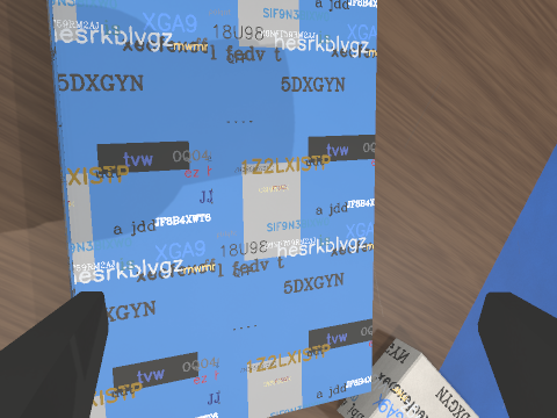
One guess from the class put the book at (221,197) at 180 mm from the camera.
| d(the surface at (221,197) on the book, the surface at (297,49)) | 65 mm |
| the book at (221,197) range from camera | 200 mm |
